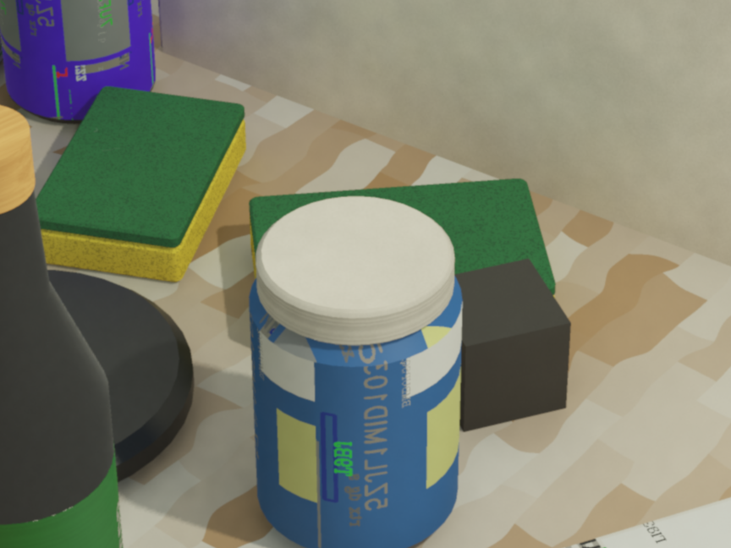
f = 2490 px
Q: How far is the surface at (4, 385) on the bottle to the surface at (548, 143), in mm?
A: 381 millimetres
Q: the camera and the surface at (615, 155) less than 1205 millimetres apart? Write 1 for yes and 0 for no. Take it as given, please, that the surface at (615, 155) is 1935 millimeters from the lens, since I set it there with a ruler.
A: 0
